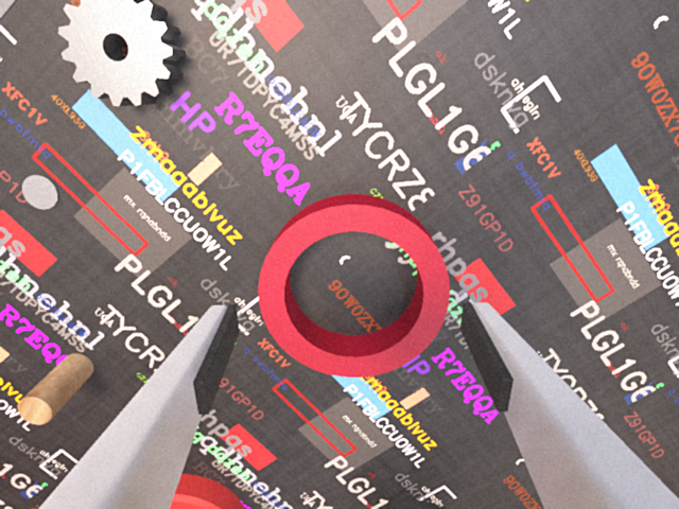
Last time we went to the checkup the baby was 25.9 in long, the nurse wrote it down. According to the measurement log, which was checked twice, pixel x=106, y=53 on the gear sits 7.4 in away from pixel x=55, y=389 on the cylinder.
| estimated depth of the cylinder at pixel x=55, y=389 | 10.1 in. |
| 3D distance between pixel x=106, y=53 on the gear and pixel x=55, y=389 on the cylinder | 7.4 in. |
